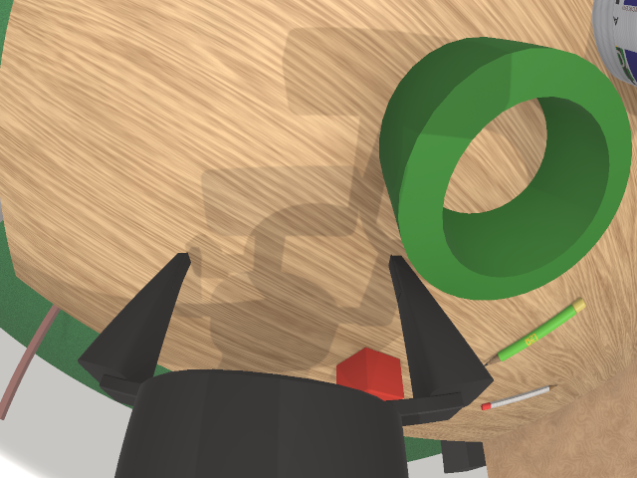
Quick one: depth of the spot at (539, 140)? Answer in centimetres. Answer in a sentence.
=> Relative to the camera, the spot at (539, 140) sits at a depth of 11.6 cm.
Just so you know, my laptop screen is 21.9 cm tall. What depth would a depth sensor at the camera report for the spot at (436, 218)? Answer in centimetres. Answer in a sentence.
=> The spot at (436, 218) has a depth from the camera of 9.3 cm.
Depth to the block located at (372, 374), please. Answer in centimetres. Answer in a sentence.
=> The camera sees the block located at (372, 374) at a depth of 21.2 cm.
